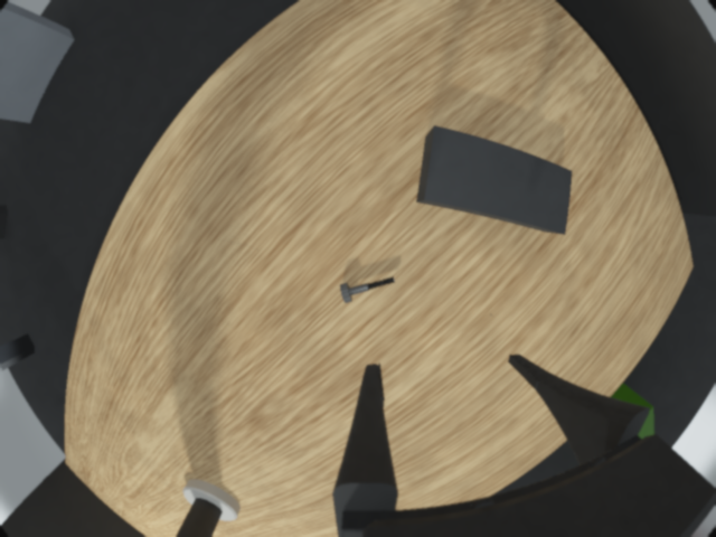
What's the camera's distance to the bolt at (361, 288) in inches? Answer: 7.5
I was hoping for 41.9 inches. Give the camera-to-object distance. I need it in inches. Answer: 7.5
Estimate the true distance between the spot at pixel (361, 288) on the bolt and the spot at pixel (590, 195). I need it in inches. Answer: 8.8
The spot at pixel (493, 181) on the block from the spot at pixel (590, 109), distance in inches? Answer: 6.6
